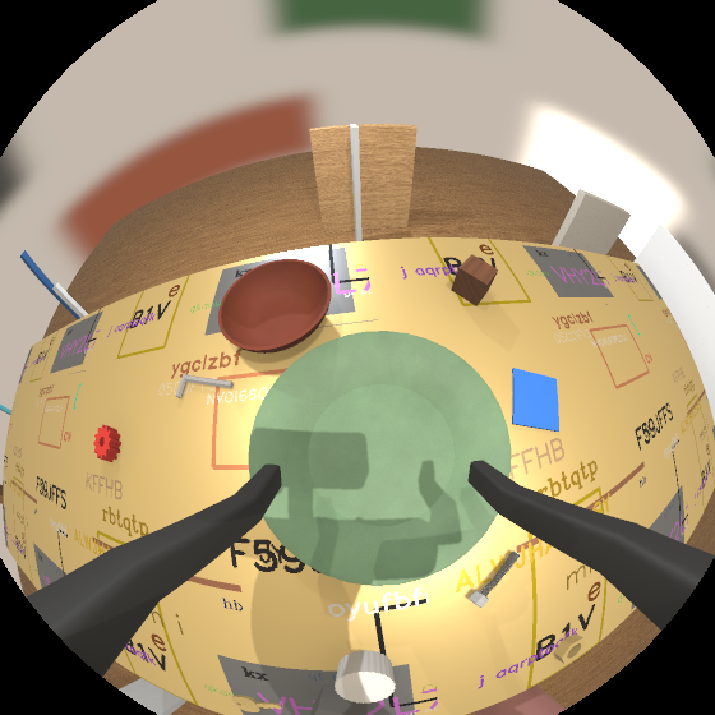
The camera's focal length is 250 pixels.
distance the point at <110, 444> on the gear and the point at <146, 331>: 13.8cm.
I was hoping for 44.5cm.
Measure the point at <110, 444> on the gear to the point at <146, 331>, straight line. 13.8cm.
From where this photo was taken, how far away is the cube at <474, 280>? 20.3cm.
